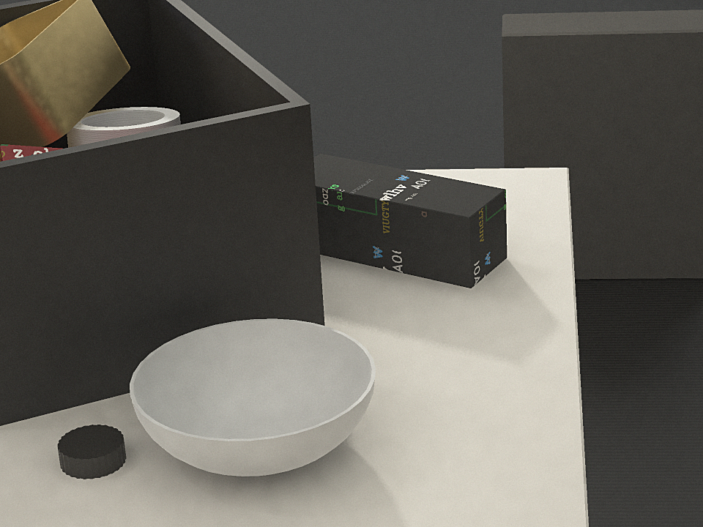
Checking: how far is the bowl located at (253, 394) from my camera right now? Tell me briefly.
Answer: Depth: 1.49 m.
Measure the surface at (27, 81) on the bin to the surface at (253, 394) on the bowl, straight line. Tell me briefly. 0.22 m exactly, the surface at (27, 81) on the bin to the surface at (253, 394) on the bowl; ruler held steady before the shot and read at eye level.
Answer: Using the given value, 0.22 m.
